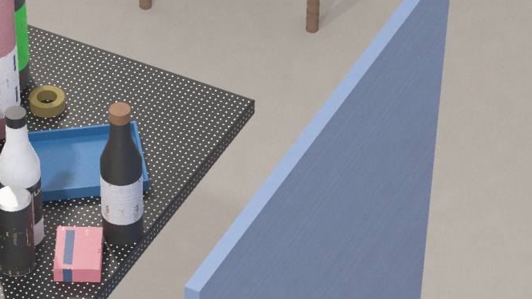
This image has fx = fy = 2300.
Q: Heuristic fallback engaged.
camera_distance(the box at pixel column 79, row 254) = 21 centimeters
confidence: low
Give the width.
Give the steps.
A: Distance ≈ 326.8 cm
Opposite edges: (54, 253), (101, 254)
Apparent span = √((101 − 54)² + (254 − 253)²) = 47 px
Actual span = distance × apparent span / focal length = 326.8 × 47 / 2300 = 6.7 cm
